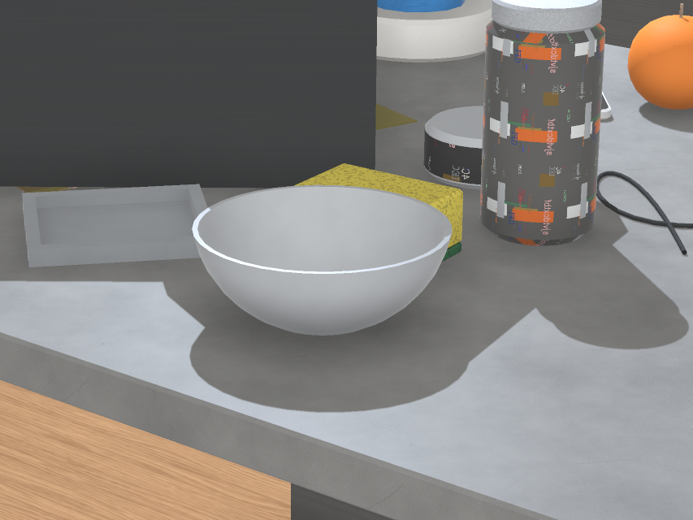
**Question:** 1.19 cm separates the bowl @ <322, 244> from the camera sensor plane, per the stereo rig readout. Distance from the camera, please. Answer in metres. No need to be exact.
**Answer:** It looks closer to 1.19 m, so I'd double-check that 1.19 cm.

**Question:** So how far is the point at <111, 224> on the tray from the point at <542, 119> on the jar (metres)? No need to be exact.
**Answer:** roughly 0.28 m

